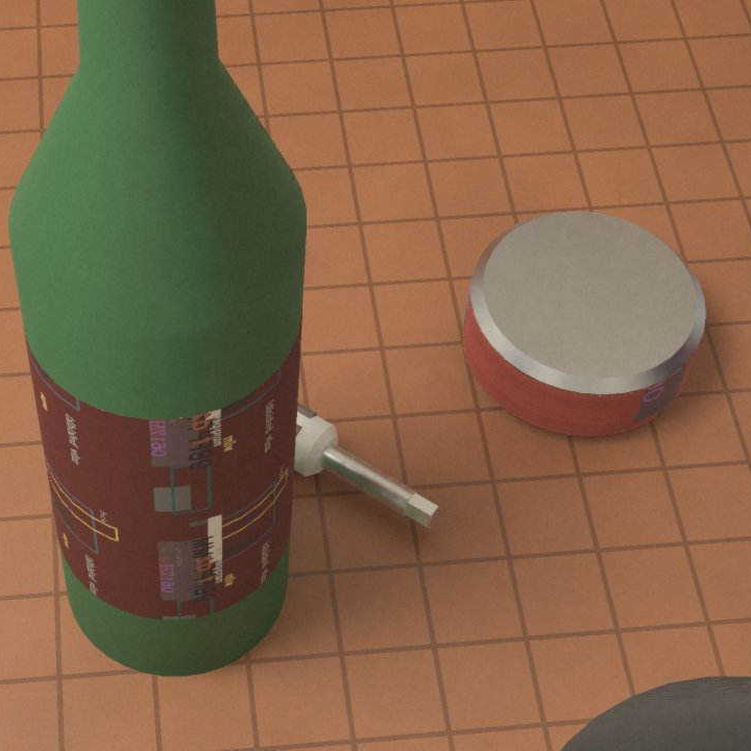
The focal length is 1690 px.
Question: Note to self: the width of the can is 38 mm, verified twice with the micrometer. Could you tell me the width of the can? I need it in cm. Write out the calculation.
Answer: Actual size = 3.8 cm (your figure)
So the width is 3.8 cm.
